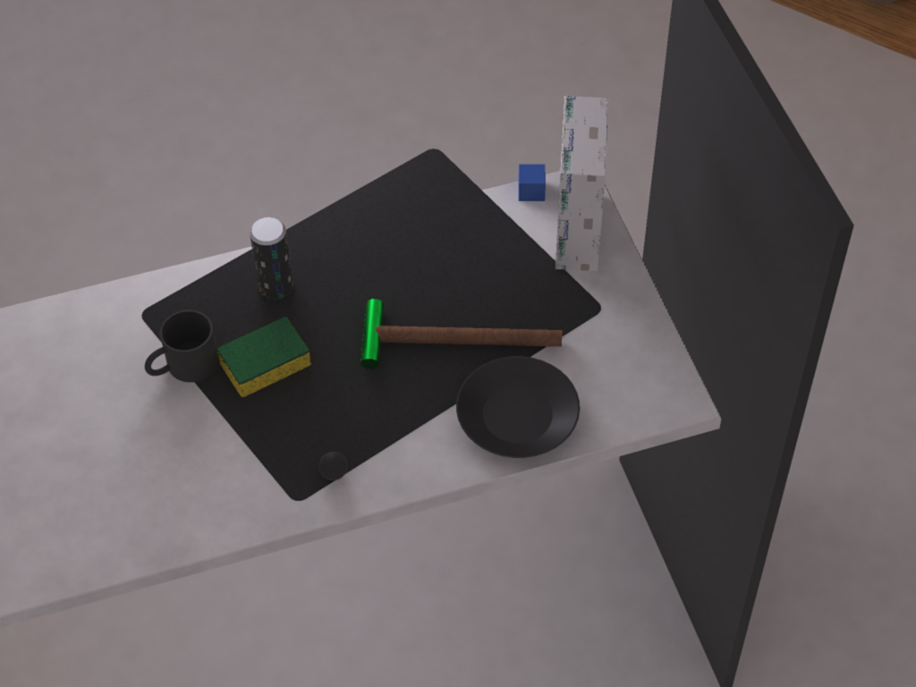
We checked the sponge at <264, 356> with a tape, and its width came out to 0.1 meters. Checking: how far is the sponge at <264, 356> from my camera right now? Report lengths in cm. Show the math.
Real span ~ 10.0 cm (your figure)
Opposite edges: (252, 332), (276, 381)
Span in the image = sqrt((276 - 252)**2 + (381 - 332)**2) = 55 px
Focal length ~ 1710 px
Depth = focal length * real span / span in the image = 1710 * 10.0 / 55 = 310.9 cm
